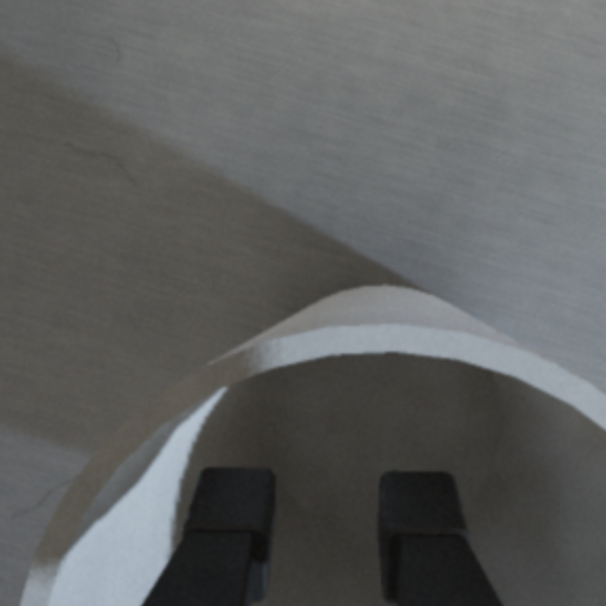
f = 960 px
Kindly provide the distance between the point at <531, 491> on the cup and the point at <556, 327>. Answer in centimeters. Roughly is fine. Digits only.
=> 4
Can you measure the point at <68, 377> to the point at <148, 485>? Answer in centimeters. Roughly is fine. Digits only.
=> 9
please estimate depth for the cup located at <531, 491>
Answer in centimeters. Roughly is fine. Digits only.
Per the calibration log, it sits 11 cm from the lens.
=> 11
